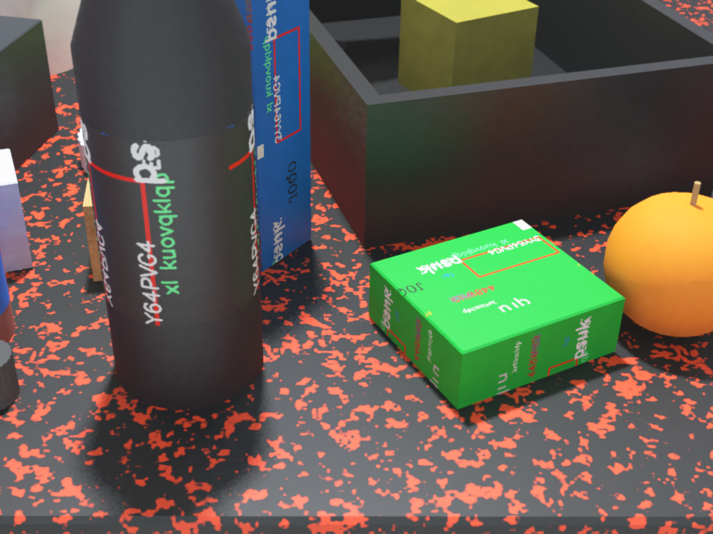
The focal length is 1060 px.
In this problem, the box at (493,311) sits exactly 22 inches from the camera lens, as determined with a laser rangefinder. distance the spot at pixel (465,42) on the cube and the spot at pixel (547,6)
6.3 inches.

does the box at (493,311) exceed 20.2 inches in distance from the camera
Yes.

